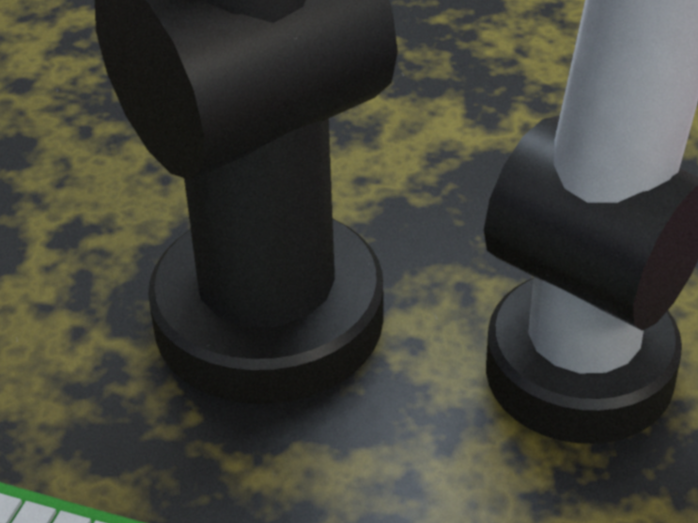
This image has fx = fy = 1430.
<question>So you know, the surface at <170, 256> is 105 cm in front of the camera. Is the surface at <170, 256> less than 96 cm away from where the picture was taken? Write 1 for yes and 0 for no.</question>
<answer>0</answer>
